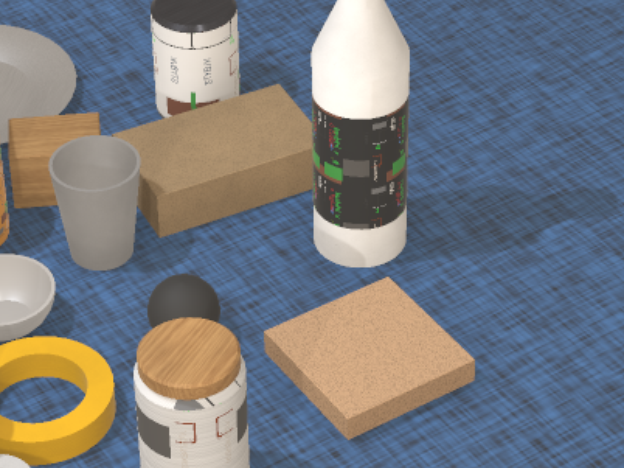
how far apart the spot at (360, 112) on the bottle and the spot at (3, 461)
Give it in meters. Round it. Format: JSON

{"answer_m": 0.4}

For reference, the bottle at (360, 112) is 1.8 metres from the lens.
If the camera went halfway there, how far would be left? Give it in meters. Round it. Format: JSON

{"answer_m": 0.9}

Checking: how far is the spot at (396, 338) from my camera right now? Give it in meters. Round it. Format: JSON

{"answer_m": 1.8}

